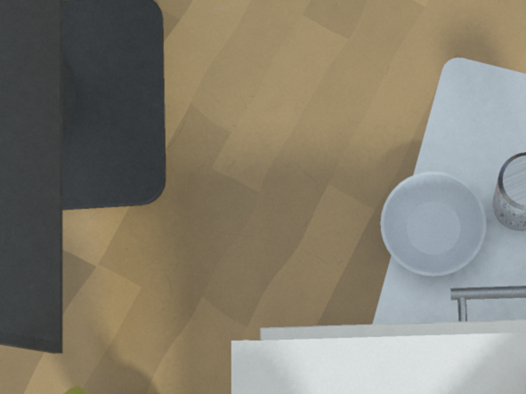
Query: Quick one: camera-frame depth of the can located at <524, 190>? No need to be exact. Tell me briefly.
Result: Roughly 114 cm.
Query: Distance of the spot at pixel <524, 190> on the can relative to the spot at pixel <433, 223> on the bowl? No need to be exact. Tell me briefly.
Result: Around 15 cm.
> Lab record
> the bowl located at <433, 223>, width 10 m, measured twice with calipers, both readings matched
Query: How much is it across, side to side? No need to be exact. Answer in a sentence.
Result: Roughly 10 cm. The 10 m figure must have the wrong number or unit.
